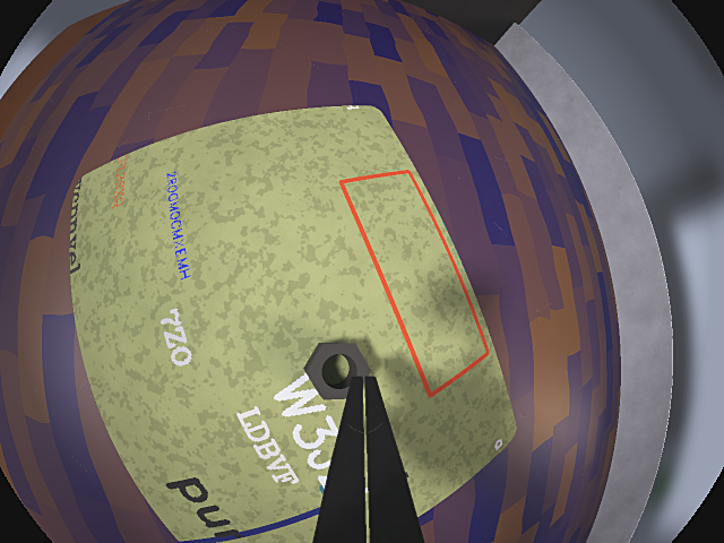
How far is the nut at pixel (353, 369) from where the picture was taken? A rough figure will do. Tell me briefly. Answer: Depth: 14 cm.
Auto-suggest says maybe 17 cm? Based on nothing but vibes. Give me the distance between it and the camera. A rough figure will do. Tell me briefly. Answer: Looks like 14 cm.
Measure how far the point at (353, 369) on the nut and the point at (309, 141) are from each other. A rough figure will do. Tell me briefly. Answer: My estimate is 17 cm.
